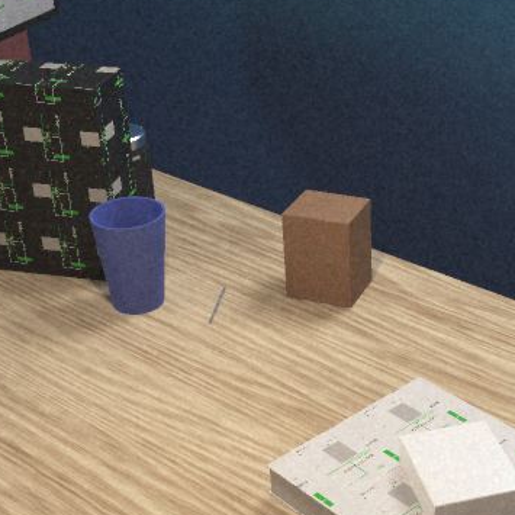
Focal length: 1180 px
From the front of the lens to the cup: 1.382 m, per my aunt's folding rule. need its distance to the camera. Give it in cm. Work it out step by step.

Distance from the camera = 138.2 cm (your figure)
Answer: 138.2 cm
